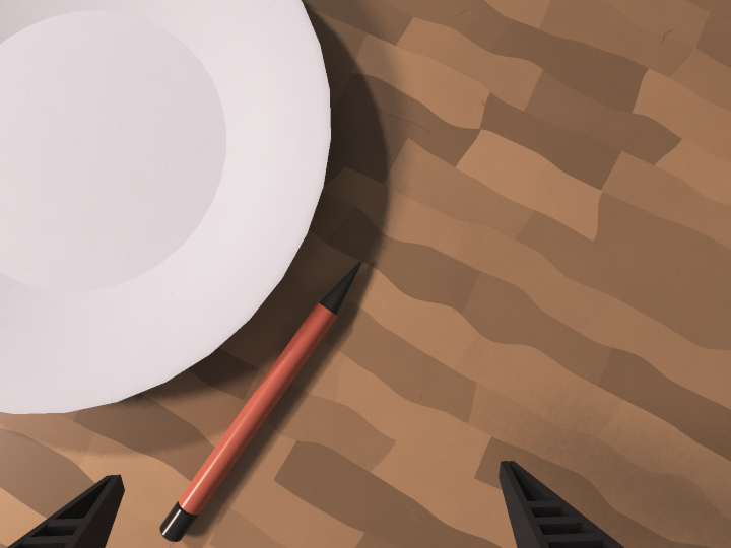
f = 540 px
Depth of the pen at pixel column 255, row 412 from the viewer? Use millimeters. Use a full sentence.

The pen at pixel column 255, row 412 is at a depth of 210 millimeters.

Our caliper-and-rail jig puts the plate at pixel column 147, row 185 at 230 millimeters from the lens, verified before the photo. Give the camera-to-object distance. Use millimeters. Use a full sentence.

The camera depth at the plate at pixel column 147, row 185 is 230 millimeters.

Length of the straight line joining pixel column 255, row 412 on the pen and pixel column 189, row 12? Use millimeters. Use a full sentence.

Measured in 3D, the distance from pixel column 255, row 412 on the pen to pixel column 189, row 12 is 171 millimeters.

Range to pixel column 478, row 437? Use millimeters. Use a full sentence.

Seen from the camera, pixel column 478, row 437 lies at a depth of 215 millimeters.

